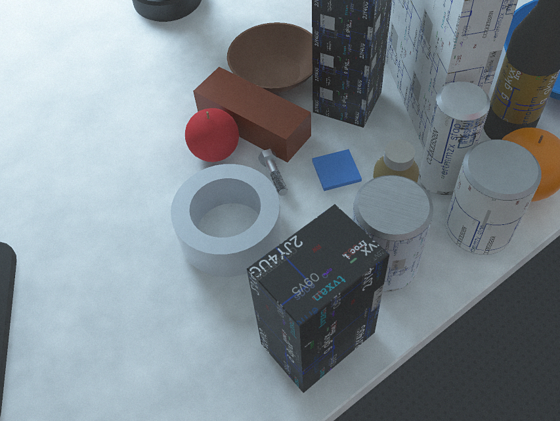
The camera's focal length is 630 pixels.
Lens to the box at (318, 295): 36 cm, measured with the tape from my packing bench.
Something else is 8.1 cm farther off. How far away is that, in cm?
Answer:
44.1 cm.
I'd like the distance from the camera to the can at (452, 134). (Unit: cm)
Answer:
47.1 cm.
